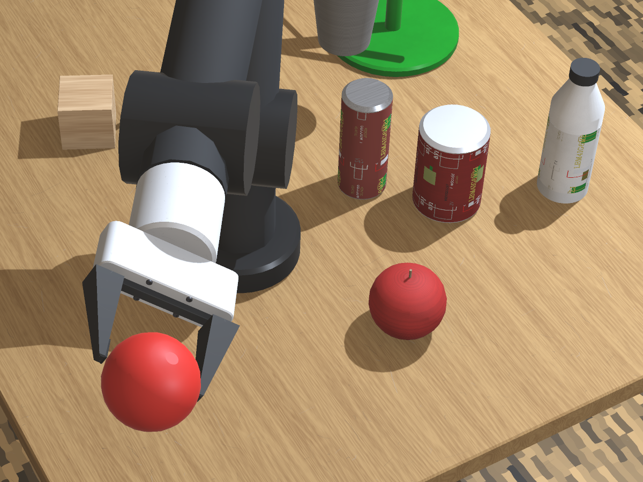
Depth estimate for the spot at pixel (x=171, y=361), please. 1102 mm
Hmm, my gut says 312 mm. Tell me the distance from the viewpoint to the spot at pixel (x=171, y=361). 1102 mm
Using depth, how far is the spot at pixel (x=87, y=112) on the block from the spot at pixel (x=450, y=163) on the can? 402 mm
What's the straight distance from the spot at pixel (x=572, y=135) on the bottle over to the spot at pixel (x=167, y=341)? 652 mm
